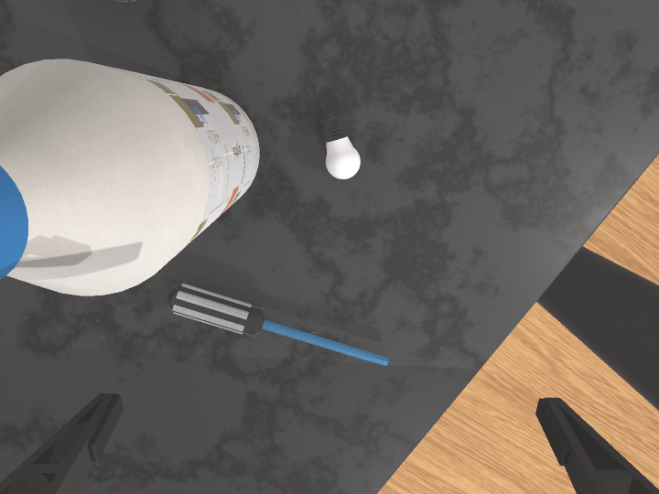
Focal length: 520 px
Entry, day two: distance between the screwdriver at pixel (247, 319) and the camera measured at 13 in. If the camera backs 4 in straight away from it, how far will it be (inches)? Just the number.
17

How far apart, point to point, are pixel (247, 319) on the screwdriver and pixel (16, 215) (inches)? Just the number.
9

